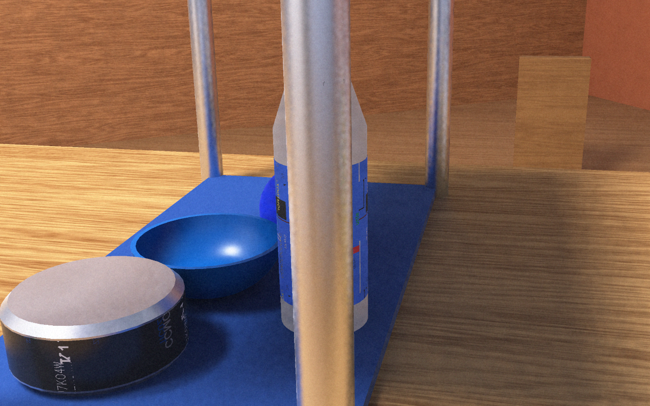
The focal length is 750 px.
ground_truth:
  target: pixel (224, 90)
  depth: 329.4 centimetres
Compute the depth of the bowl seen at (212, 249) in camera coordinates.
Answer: Around 41.3 centimetres.
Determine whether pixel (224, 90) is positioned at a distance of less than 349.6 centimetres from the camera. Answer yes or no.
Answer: Yes.
